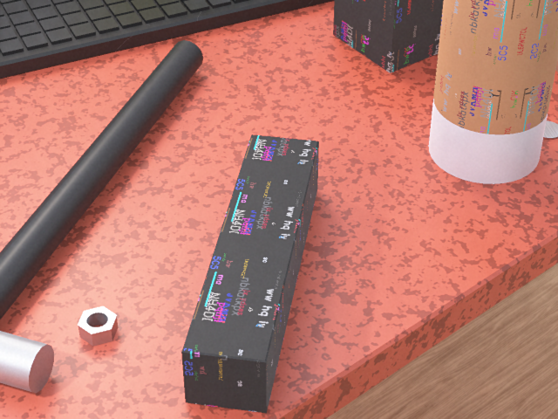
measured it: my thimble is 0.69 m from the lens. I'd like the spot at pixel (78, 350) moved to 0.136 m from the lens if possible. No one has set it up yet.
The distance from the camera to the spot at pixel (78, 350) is 0.633 m.
